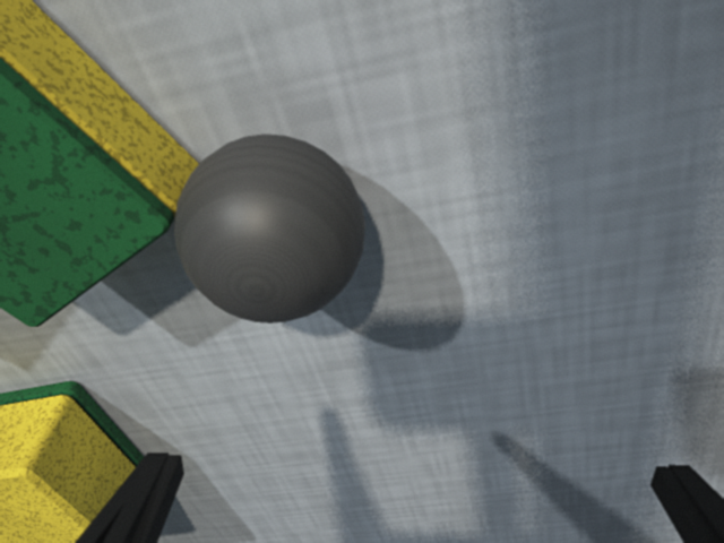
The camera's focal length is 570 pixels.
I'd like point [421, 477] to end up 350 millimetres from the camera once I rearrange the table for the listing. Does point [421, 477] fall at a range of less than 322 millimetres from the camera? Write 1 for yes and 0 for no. 1
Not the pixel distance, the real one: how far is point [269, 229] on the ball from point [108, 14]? Around 68 millimetres
